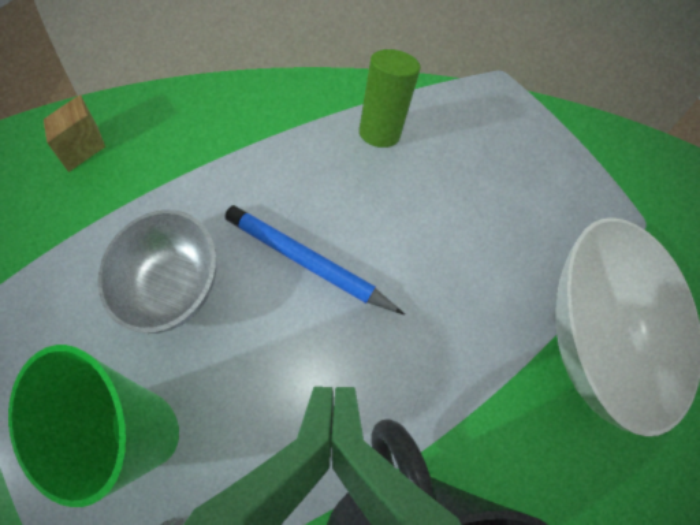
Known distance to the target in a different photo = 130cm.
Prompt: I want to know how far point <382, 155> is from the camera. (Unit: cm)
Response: 28.9cm

